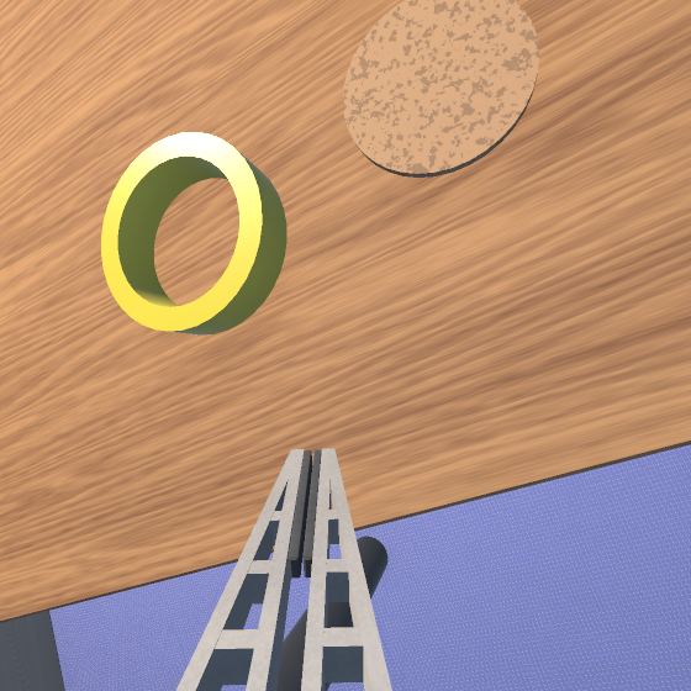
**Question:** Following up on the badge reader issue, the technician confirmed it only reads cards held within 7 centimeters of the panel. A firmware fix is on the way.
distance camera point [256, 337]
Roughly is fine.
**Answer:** It's roughly 20 centimeters from the lens.

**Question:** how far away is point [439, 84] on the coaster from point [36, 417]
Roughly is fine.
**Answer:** Somewhere around 31 centimeters.

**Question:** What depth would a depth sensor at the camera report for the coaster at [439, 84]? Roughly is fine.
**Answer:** The coaster at [439, 84] sits about 17 centimeters away.

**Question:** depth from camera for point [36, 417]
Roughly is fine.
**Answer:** I'd estimate 26 centimeters.

